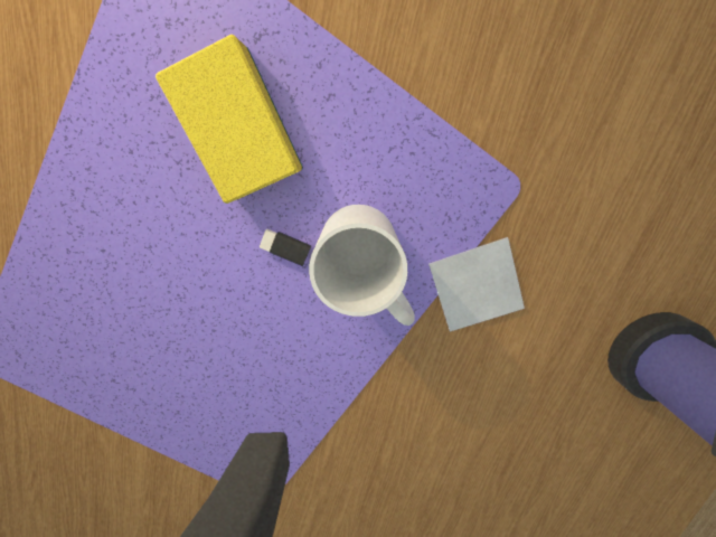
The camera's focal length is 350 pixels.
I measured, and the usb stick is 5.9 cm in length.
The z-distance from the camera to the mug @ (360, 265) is 32.6 cm.
